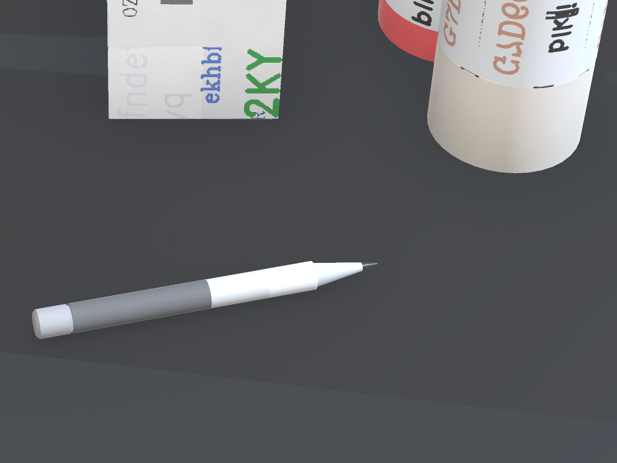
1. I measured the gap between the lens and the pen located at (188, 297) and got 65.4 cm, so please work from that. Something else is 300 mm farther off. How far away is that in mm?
954 mm
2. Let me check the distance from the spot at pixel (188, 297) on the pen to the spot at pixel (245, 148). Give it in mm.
95 mm
